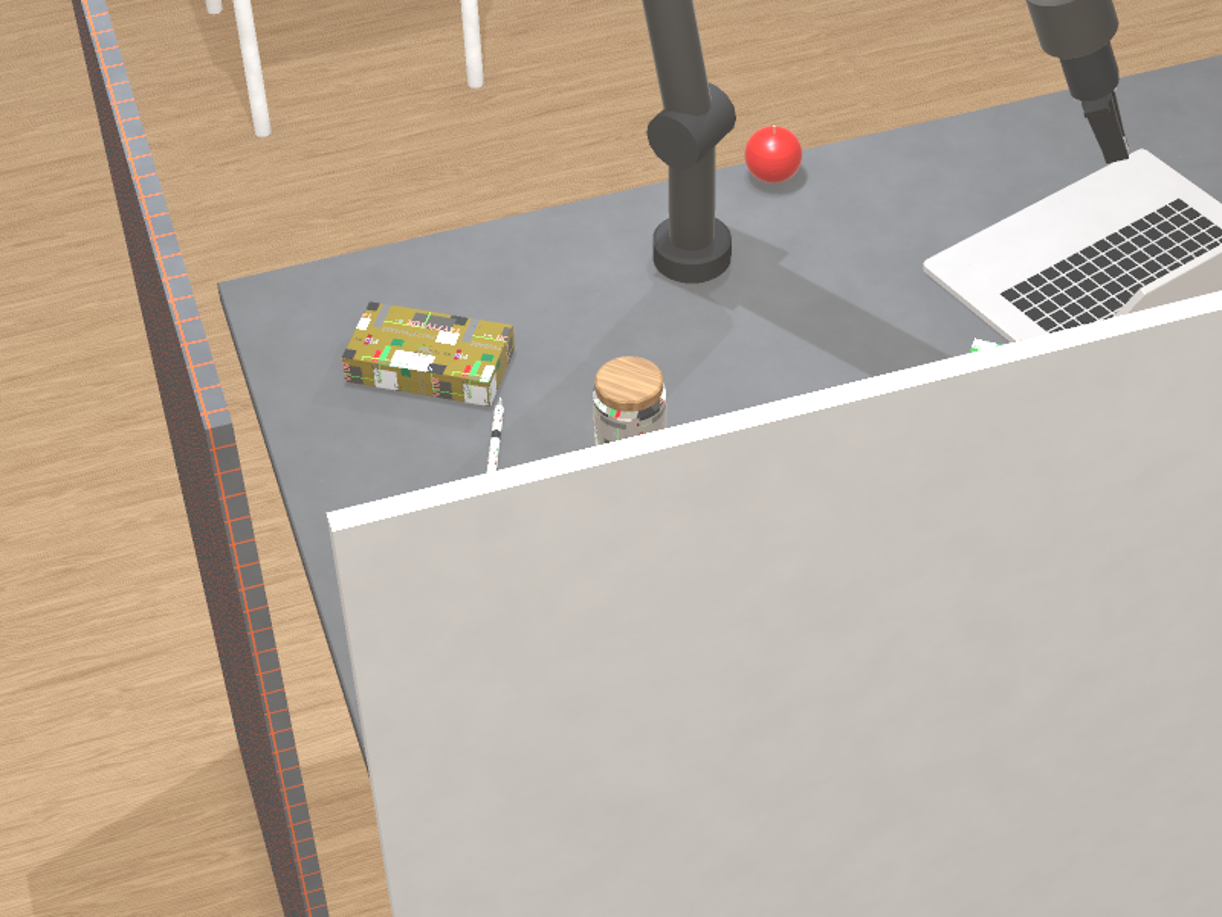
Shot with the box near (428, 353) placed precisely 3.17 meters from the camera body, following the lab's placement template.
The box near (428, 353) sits 3.17 meters from the camera.
